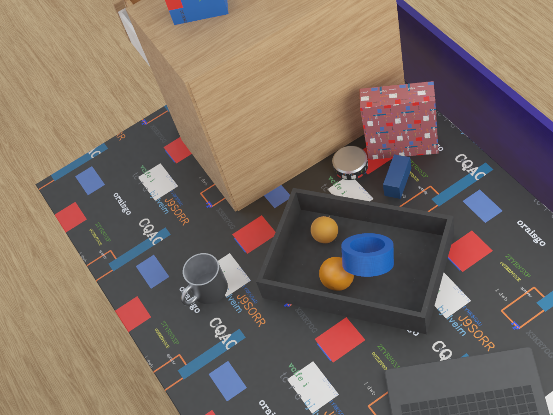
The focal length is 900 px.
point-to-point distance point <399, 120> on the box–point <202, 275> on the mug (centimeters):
59
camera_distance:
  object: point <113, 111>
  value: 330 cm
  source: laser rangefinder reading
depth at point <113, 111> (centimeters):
330
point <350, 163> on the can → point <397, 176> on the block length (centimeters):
13
